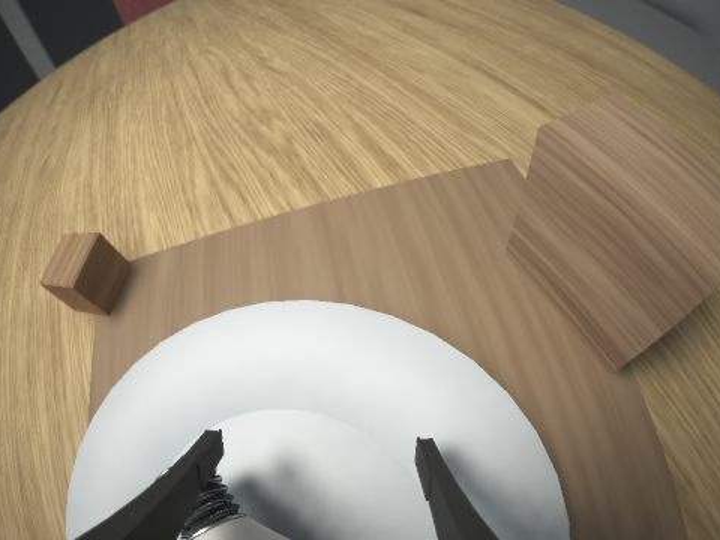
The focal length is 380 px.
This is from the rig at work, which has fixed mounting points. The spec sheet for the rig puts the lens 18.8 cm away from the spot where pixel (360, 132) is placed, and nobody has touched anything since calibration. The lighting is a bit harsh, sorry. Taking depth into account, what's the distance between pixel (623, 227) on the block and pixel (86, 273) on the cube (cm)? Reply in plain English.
It comes to 18.8 cm.
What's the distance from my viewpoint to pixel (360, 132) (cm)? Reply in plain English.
18.8 cm from the camera.
